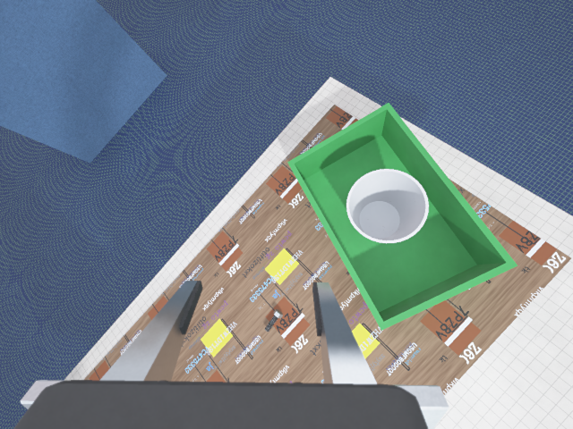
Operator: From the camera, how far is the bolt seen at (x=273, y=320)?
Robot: That's 37.7 centimetres.
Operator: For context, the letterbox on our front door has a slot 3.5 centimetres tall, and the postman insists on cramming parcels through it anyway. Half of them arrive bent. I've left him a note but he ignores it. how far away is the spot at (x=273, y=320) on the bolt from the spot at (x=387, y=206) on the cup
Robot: I get 23.9 centimetres.
